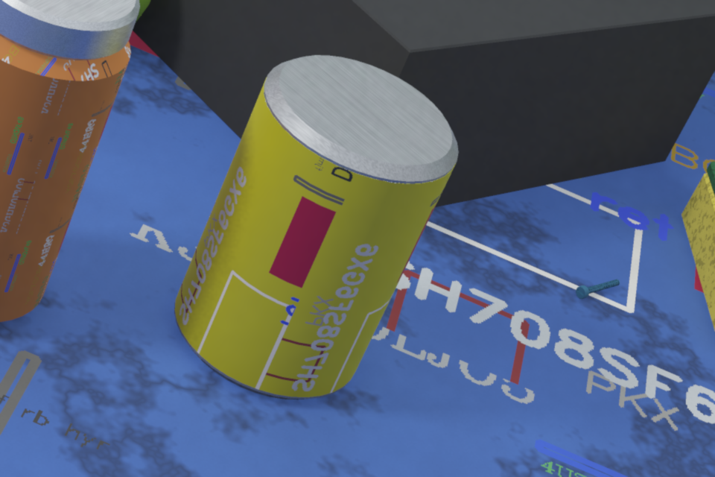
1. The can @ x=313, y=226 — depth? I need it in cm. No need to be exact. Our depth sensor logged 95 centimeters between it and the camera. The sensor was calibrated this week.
95 centimeters
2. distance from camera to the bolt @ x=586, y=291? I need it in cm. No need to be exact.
approx. 119 centimeters
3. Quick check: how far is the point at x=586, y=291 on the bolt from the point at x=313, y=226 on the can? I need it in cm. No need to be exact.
approx. 29 centimeters
